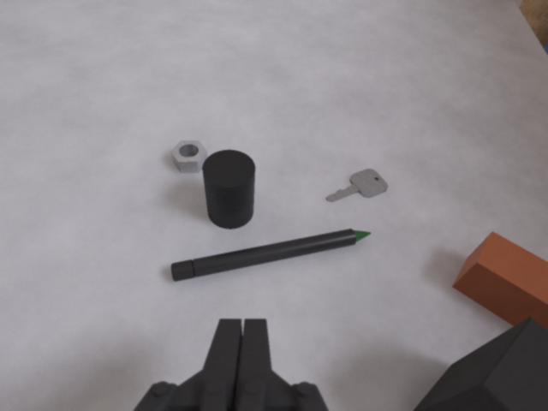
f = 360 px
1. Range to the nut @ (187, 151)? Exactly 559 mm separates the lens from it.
559 mm
